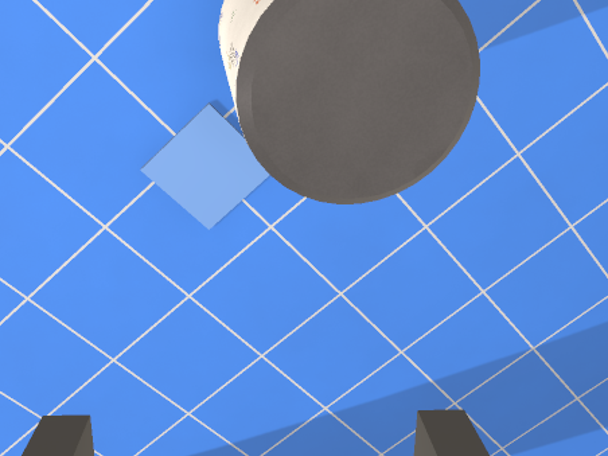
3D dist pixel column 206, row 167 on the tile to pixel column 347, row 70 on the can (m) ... 0.134
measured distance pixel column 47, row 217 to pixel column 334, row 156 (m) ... 0.174
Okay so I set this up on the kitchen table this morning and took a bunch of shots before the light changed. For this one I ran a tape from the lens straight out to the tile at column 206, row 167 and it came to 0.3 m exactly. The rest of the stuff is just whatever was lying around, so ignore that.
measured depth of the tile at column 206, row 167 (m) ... 0.3
